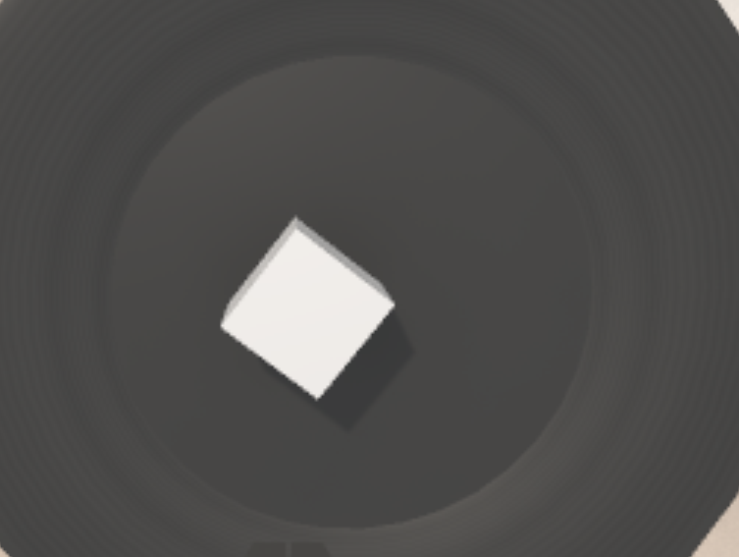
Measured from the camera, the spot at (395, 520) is 0.203m away.
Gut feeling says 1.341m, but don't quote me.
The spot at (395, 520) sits 0.203m from the camera.
